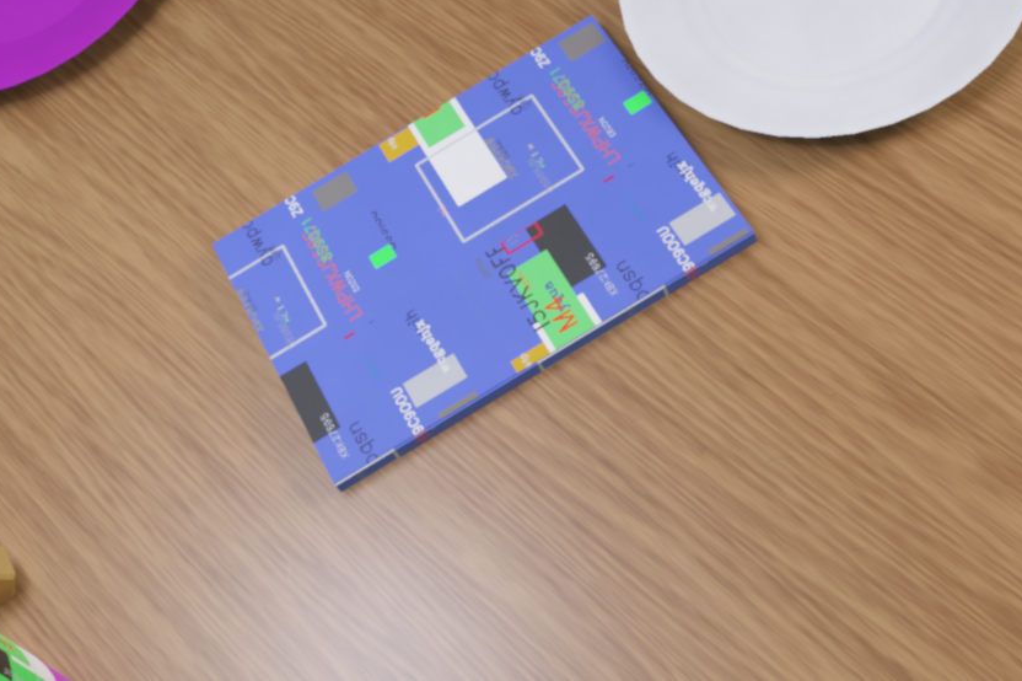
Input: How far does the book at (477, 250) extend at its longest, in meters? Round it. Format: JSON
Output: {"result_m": 0.24}
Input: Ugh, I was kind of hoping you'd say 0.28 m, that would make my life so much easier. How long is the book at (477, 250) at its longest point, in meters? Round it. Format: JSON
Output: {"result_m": 0.24}
